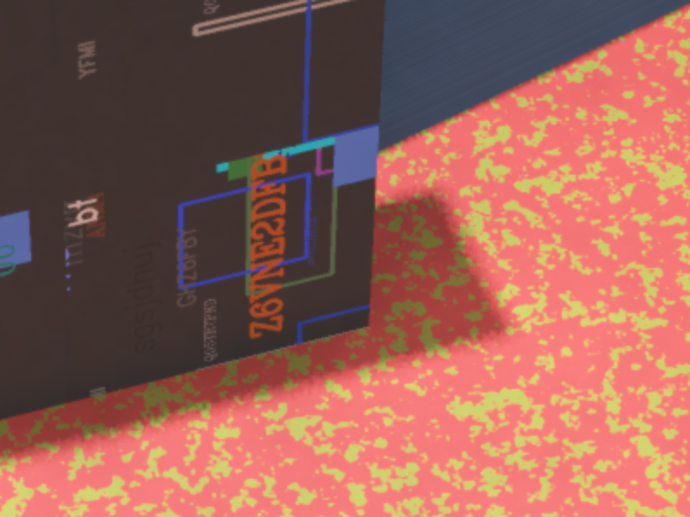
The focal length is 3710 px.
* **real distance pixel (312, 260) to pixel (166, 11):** 0.16 m
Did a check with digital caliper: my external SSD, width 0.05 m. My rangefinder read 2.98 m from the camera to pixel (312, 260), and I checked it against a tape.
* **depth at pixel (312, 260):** 2.98 m
